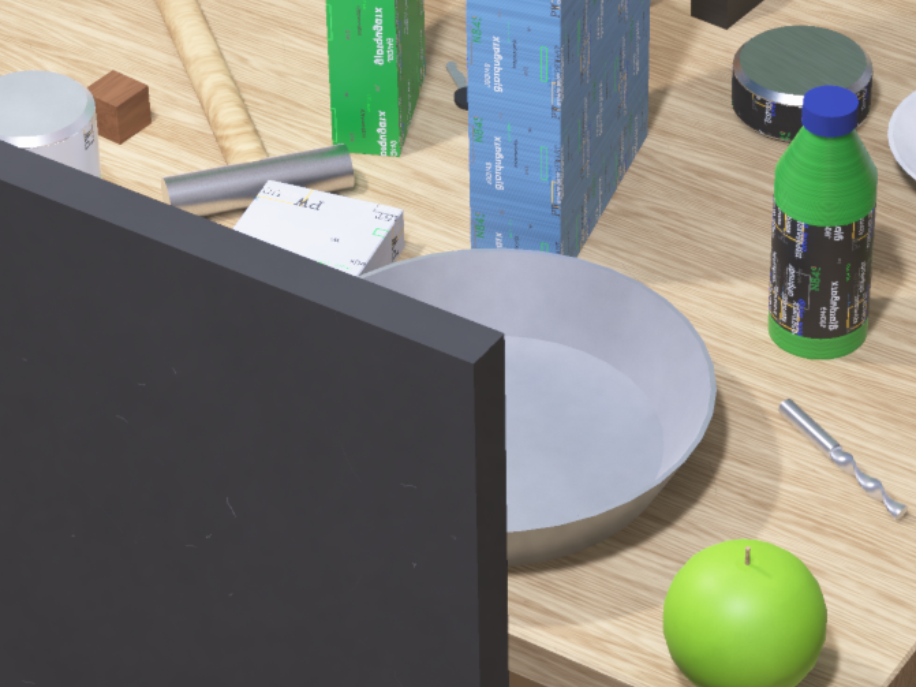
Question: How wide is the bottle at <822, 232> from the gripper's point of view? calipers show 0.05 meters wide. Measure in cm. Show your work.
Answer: Actual span ≈ 5.0 cm (given)
There's nothing to calculate: the width is 5.0 cm.
